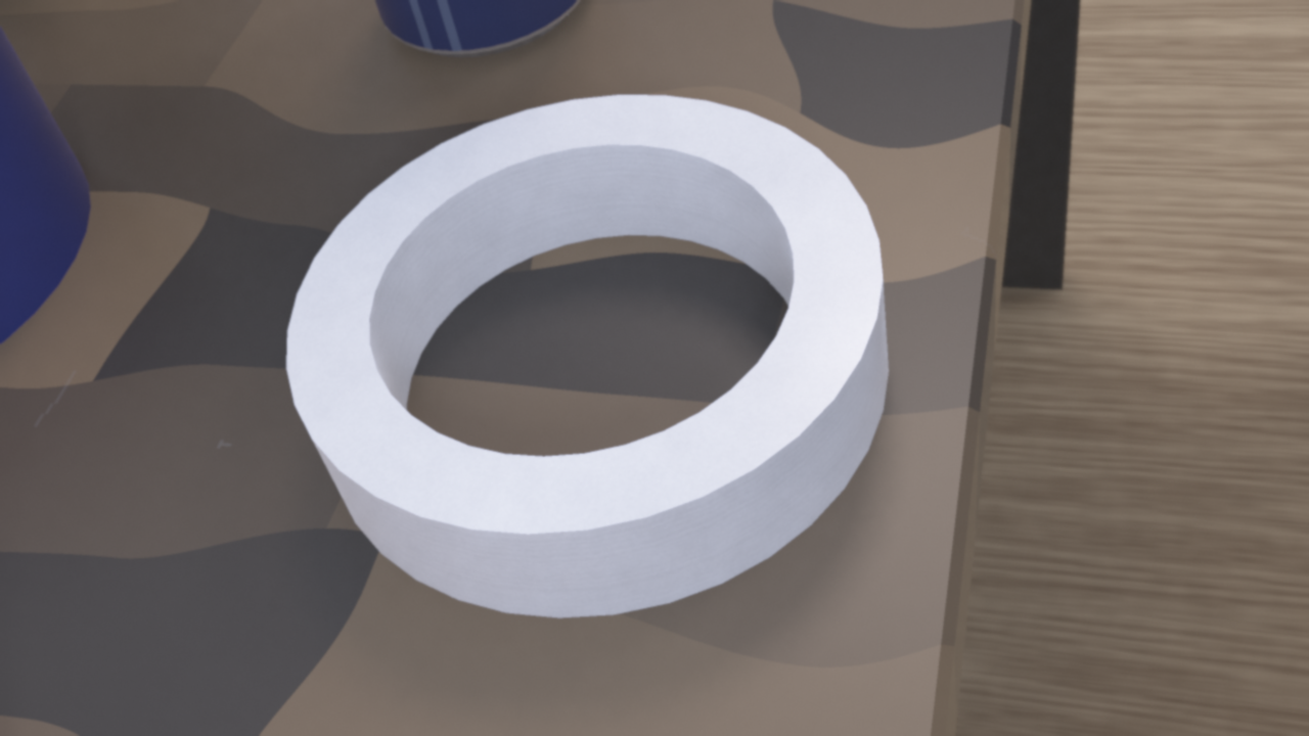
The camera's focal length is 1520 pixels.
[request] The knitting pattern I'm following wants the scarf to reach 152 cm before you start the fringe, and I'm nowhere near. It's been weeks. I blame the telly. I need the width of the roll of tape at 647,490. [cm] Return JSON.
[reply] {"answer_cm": 10}
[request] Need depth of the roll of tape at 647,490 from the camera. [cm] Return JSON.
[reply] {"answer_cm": 23.5}
